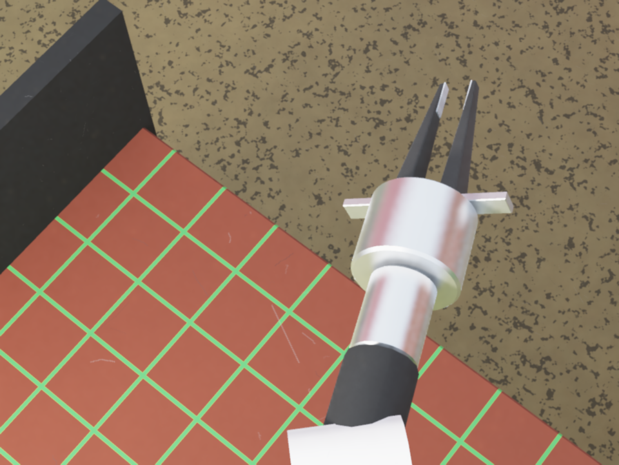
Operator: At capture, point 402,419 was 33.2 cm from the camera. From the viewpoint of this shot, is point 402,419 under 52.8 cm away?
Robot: Yes
